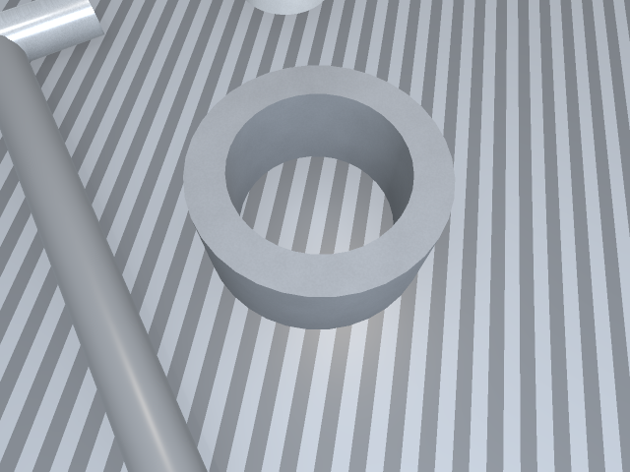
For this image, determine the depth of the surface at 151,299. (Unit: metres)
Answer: around 0.217 m
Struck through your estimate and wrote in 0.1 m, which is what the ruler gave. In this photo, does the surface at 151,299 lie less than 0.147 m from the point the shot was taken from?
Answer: yep
